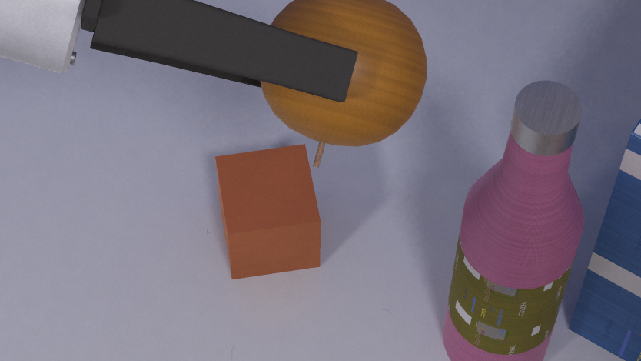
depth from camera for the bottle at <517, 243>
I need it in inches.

29 inches

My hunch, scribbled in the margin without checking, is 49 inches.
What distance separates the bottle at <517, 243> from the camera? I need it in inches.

29 inches

